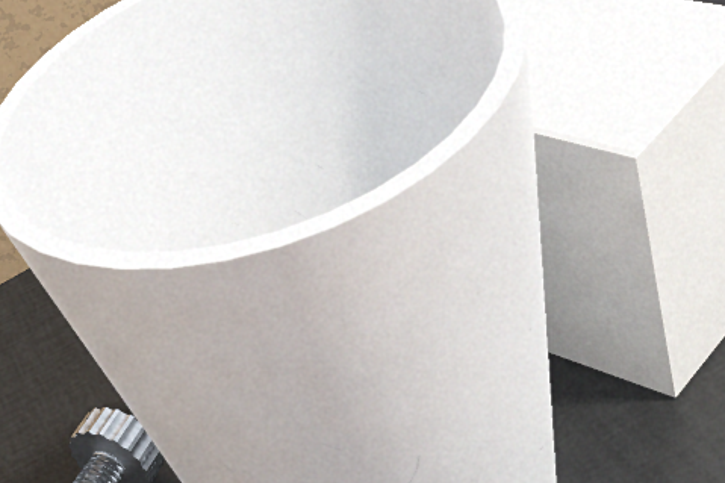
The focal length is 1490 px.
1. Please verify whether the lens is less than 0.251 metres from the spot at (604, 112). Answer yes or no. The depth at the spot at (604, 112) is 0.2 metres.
yes
